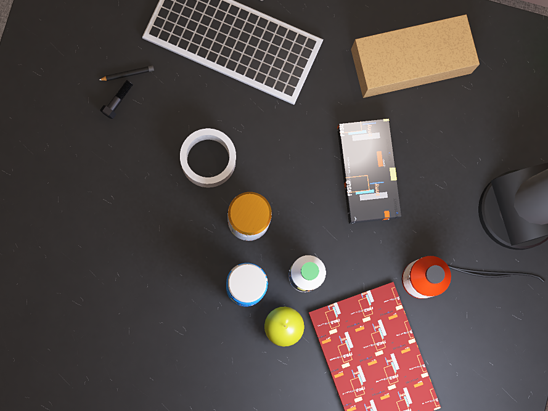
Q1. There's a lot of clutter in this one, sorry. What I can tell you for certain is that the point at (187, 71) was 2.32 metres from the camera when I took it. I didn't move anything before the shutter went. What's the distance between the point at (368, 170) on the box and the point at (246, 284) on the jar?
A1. About 0.35 metres

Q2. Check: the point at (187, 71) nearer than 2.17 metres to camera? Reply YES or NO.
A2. NO

